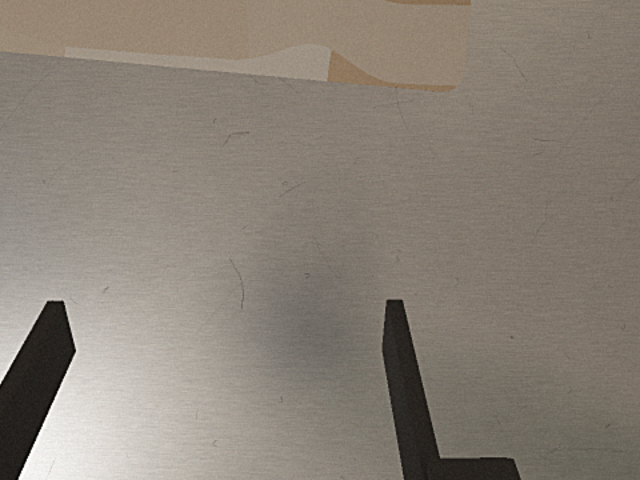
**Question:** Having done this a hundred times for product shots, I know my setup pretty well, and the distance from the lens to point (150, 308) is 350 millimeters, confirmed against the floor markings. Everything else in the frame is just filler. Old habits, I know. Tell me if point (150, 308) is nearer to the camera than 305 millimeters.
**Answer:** no

